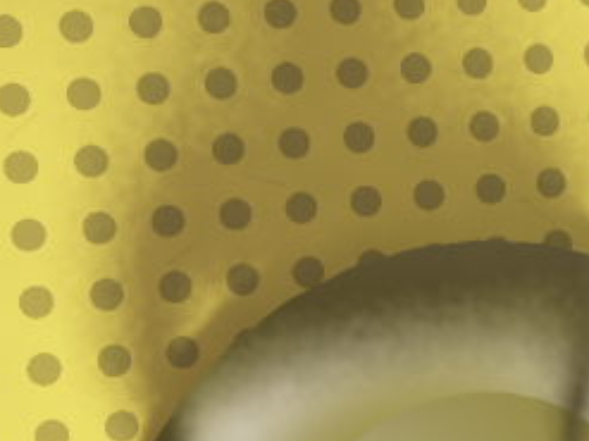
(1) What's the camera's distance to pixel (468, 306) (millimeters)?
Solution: Approx. 176 mm
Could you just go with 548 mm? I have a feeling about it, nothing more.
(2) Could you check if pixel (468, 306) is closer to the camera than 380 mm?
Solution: Yes
